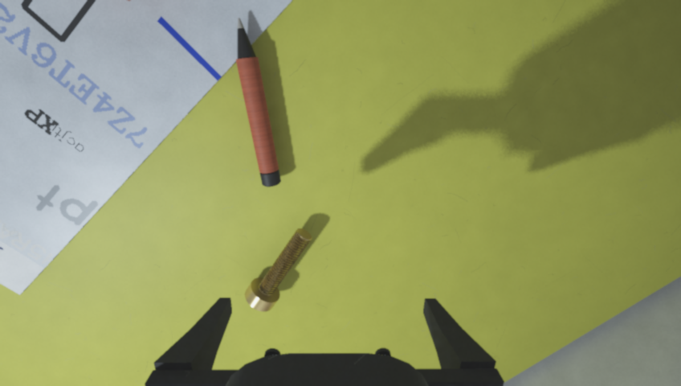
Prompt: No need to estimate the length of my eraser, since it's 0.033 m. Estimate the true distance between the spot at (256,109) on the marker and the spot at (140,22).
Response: It comes to 0.07 m.

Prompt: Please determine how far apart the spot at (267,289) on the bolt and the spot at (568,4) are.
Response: I'd say 0.25 m.

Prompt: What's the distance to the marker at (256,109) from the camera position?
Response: 0.18 m from the camera.

